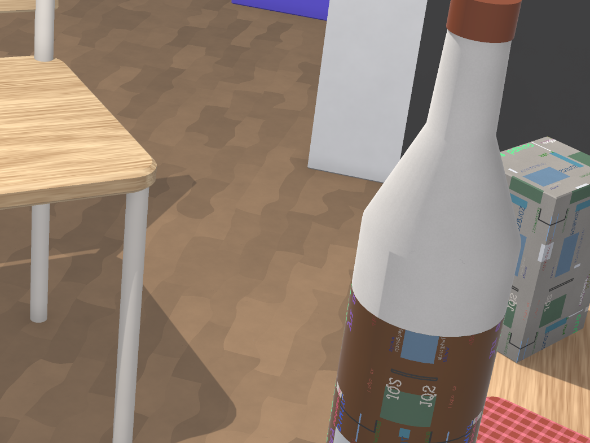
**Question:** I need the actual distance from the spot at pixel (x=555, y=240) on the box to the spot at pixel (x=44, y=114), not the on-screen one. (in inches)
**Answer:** Looks like 39 inches.

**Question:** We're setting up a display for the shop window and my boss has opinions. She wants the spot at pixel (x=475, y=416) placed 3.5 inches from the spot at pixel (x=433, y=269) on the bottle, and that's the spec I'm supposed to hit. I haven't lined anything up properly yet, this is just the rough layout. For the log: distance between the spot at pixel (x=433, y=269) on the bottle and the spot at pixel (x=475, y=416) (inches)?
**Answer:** 3.8 inches

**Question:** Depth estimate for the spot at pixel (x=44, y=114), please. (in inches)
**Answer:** Its depth is about 63.6 inches.

